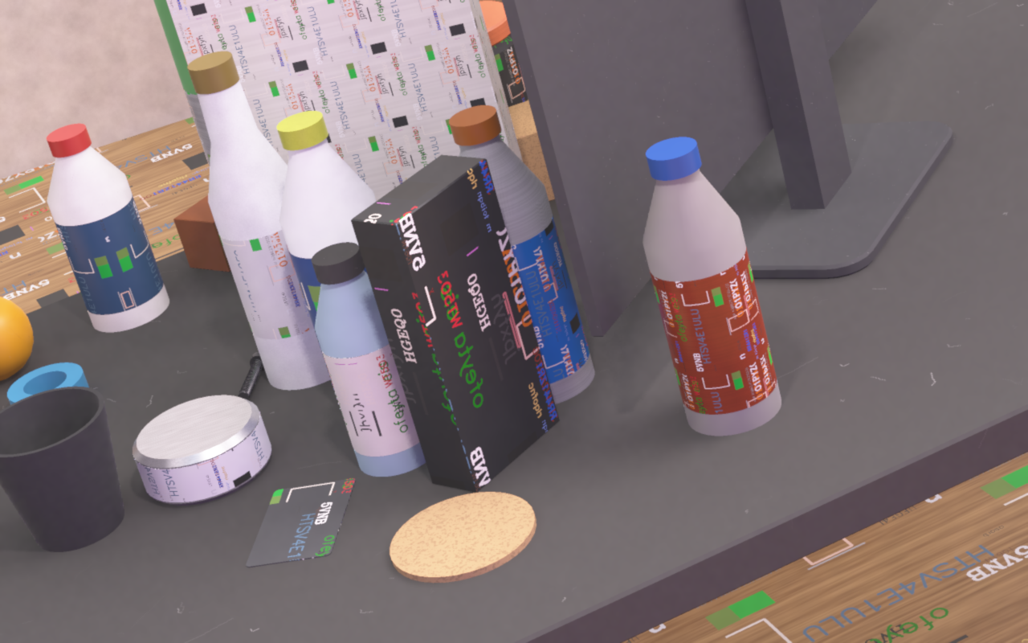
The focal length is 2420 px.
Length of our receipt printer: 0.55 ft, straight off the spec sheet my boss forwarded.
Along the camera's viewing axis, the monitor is 5 ft out.
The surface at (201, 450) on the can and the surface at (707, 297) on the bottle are 1 ft apart.
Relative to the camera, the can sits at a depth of 5 ft.
